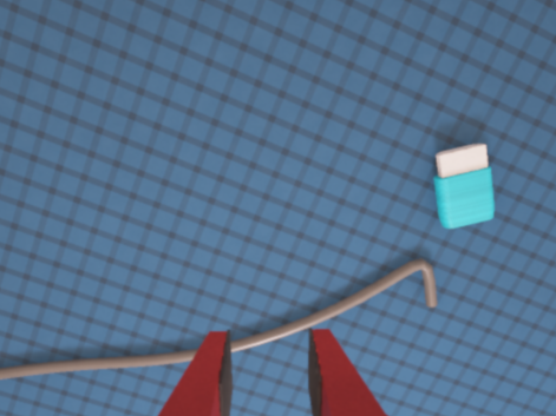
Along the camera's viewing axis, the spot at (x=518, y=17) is 21cm out.
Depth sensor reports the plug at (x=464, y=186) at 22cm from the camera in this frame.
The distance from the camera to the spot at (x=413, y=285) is 24cm.
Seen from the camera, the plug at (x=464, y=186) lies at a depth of 22cm.
